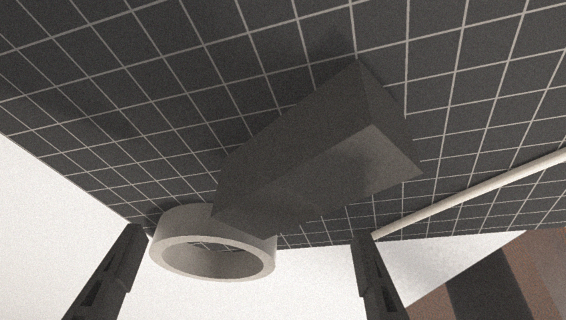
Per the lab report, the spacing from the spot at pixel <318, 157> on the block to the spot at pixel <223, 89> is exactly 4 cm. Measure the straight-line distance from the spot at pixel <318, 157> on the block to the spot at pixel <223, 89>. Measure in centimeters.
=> 4 cm
